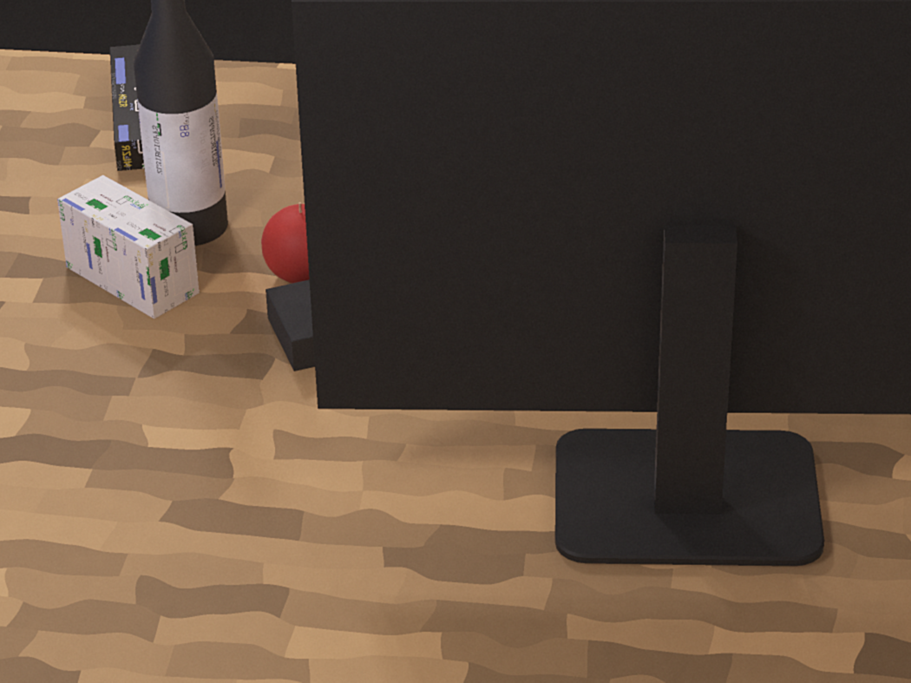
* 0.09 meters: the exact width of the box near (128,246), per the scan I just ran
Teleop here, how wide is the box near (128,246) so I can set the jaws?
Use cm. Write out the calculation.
Real size = 9.0 cm (as stated)
So the width is 9.0 cm.
